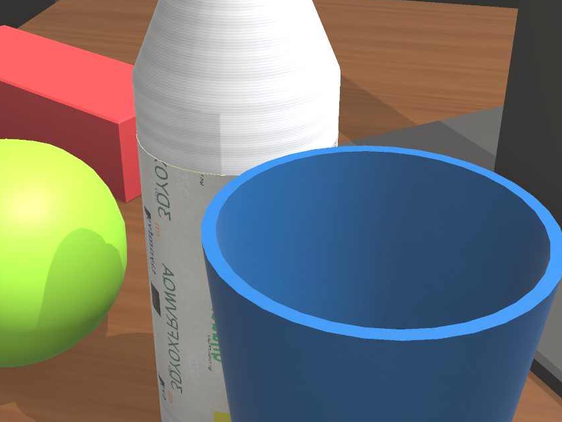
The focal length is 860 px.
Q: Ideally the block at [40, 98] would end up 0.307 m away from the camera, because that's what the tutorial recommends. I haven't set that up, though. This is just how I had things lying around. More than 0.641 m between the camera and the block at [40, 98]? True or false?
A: False
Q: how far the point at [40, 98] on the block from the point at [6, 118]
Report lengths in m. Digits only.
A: 0.036
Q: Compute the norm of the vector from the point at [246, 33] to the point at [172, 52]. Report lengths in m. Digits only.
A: 0.019
